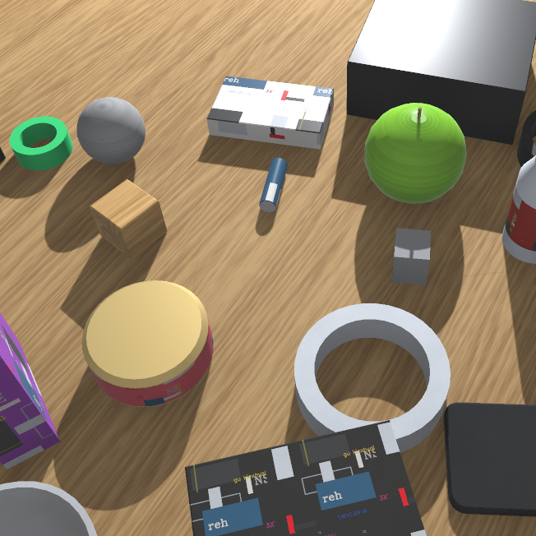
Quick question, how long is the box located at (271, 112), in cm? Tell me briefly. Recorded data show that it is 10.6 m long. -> Roughly 10.6 cm. The 10.6 m figure must have the wrong number or unit.
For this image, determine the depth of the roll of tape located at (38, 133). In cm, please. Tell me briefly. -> 65.8 cm from the camera.
